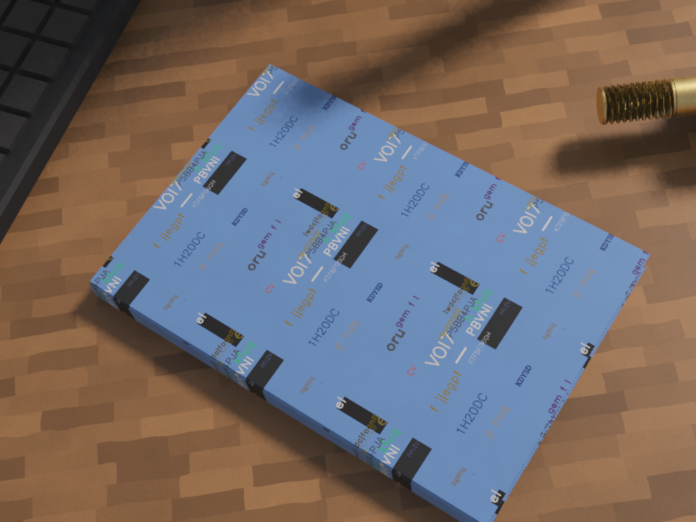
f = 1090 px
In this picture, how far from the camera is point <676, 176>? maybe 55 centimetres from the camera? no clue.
43.6 centimetres.
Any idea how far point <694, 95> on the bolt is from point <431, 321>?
13.7 centimetres.
